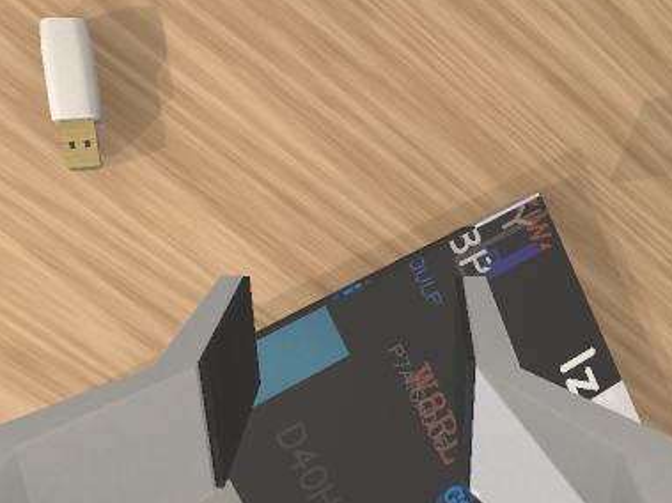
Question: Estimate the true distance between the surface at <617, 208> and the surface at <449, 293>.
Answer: roughly 7.1 centimeters

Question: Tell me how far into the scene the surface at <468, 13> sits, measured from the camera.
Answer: roughly 21.6 centimeters

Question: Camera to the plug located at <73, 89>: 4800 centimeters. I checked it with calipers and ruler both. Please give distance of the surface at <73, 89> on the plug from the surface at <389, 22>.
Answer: roughly 9.1 centimeters

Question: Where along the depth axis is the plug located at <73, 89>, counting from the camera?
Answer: It looks closer to 18.3 centimeters, so I'd double-check that 4800 centimeters.

